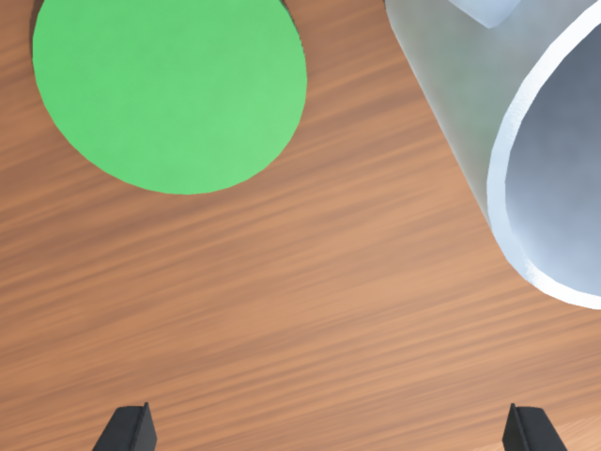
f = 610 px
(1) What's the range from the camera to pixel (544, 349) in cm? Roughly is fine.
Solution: 29
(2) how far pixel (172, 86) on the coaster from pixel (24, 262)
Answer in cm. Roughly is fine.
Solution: 10
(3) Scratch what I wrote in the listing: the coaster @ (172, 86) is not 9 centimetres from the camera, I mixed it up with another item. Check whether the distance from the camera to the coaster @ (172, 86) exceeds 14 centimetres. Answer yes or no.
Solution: yes
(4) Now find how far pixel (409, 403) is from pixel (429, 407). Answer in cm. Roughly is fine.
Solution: 1
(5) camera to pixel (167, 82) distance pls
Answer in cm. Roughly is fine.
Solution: 20
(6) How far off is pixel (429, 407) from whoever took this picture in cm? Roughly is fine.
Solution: 31
